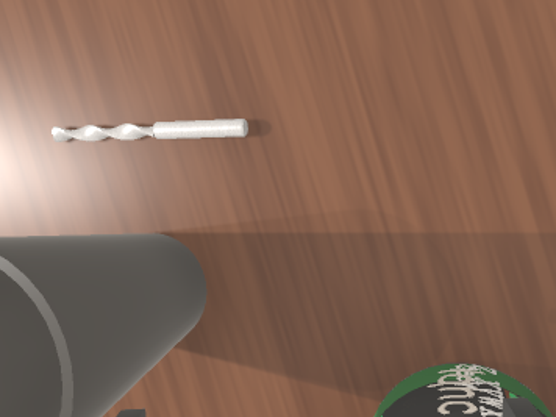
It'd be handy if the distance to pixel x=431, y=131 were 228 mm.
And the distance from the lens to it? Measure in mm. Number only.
203
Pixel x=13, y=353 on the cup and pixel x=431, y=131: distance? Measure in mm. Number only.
169
